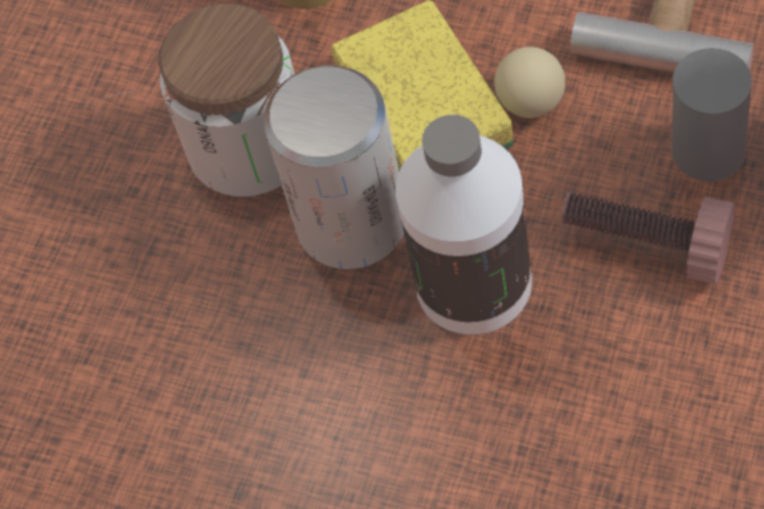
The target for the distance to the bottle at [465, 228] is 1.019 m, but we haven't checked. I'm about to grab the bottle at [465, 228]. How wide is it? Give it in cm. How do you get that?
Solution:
Distance from the camera: about 103.3 cm
Endpoints: (404, 236), (524, 212)
Size in the image = sqrt((524 - 404)^2 + (236 - 212)^2) = 122 px
Focal length: about 1940 px
Physical size = distance from the camera * size in the image / focal length = 103.3 * 122 / 1940 = 6.5 cm
